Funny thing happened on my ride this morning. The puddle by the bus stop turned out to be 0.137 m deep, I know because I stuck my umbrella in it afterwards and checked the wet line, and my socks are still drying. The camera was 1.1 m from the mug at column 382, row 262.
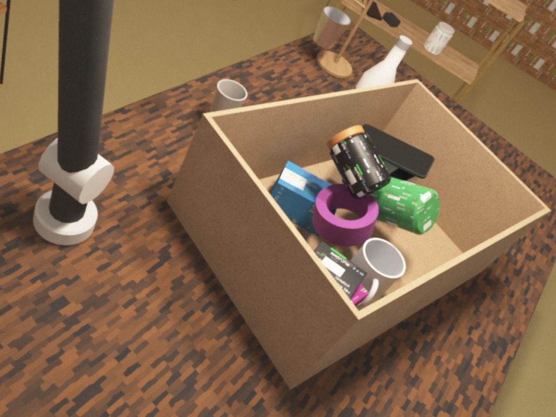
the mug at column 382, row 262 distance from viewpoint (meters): 1.1
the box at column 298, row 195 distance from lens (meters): 1.112
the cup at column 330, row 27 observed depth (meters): 1.501
